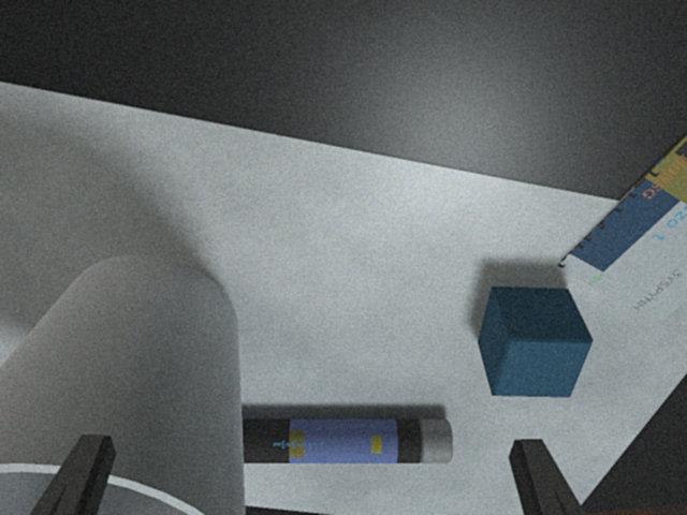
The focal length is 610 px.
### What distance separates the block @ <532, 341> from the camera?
202 mm

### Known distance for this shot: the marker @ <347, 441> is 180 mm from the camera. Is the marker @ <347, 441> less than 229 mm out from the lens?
yes

